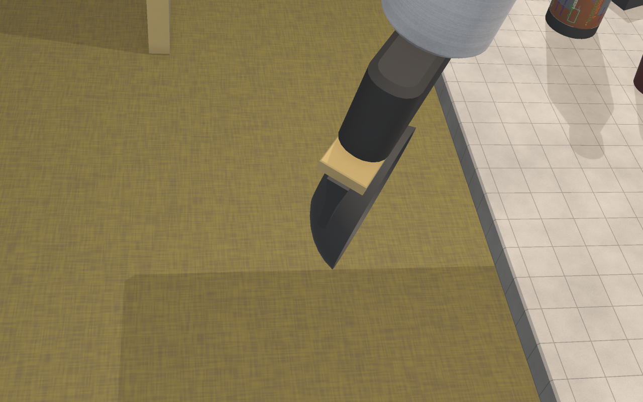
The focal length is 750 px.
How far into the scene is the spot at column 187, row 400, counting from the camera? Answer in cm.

about 150.6 centimetres

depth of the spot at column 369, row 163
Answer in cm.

about 33.2 centimetres

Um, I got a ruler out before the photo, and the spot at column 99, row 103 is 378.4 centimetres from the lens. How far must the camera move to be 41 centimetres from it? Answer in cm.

337.4 centimetres

